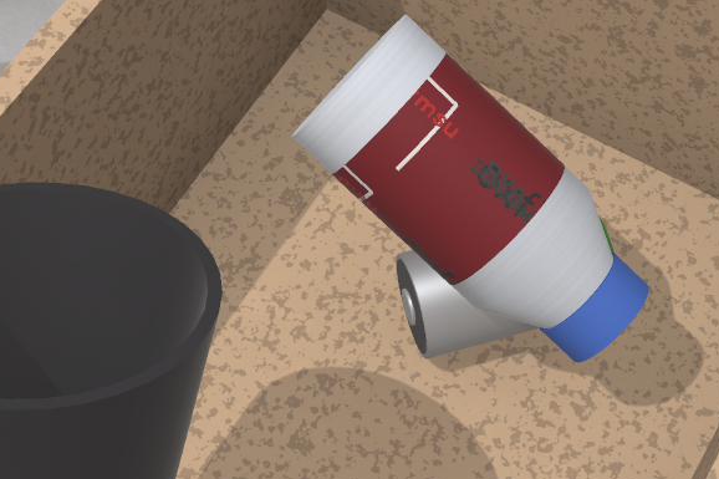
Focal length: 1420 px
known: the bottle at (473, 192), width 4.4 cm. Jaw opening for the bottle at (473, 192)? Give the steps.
Real span = 4.4 cm (your figure)
No estimate is needed, so the answer is 4.4 cm.
